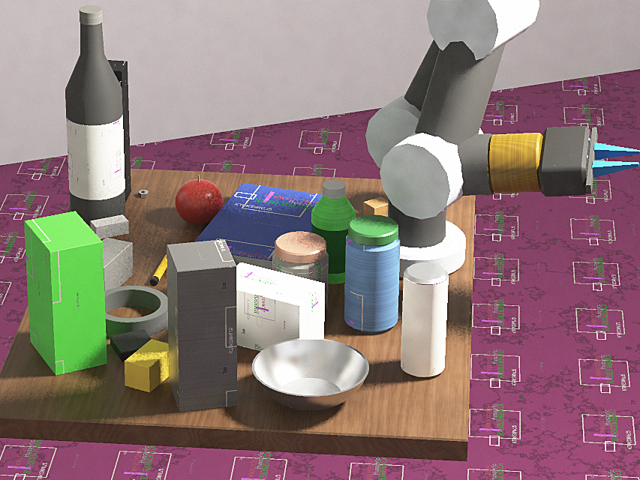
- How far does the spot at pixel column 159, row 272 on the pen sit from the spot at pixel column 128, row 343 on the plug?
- 0.2 meters.
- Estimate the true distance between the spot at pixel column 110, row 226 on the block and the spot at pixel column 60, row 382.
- 0.4 meters.
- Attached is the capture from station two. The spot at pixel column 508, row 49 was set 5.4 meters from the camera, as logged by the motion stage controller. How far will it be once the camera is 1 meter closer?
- 4.4 meters.
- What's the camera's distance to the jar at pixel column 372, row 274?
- 2.5 meters.
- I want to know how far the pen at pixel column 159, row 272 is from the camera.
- 2.7 meters.
